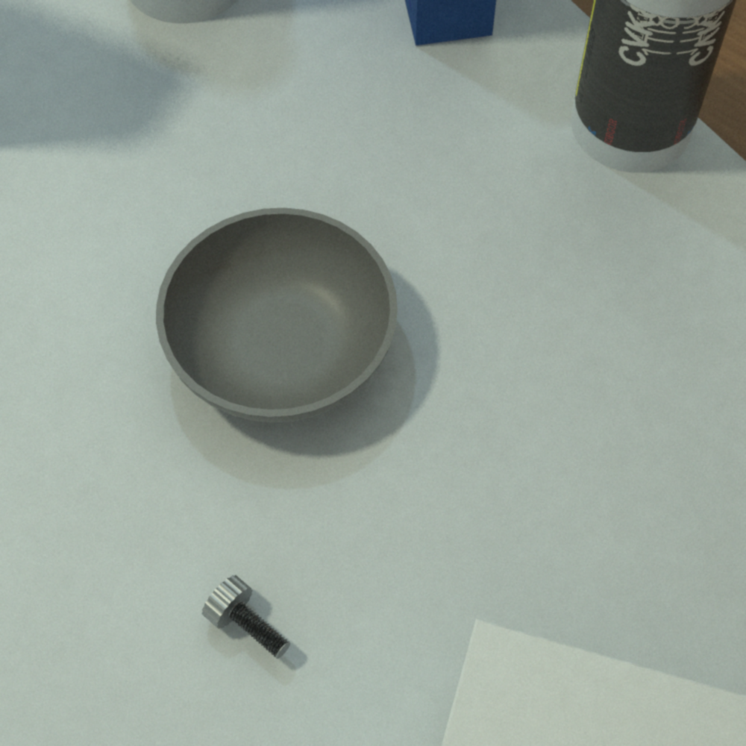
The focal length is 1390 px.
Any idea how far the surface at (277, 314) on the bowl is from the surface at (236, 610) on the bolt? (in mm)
Roughly 132 millimetres in a straight line.
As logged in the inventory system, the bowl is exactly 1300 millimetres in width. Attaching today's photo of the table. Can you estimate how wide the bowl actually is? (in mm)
I think there's been a mix-up: it looks like 95 millimetres, not 1300 millimetres.
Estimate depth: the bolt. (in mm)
Approximately 511 millimetres.
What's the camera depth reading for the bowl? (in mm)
It's about 580 millimetres away.
